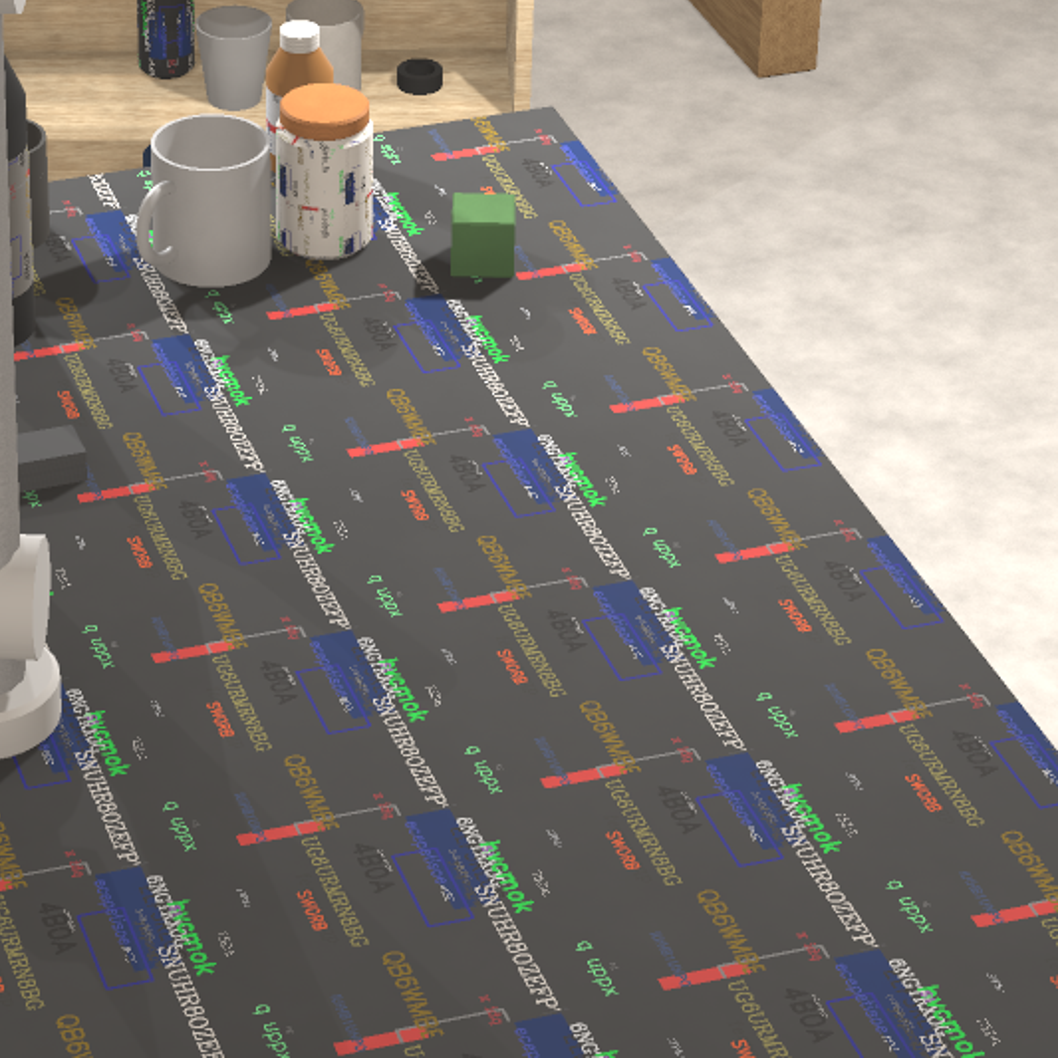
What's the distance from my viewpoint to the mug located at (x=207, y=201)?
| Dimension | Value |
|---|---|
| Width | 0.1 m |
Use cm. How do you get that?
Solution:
Real size ≈ 10.0 cm (as stated)
Edges: (143, 201), (268, 199)
Apparent size = √((268 - 143)² + (201 - 199)²) = 125 px
Focal length ≈ 3880 px
Distance from the camera = focal length × real size / apparent size = 3880 × 10.0 / 125 = 310.4 cm
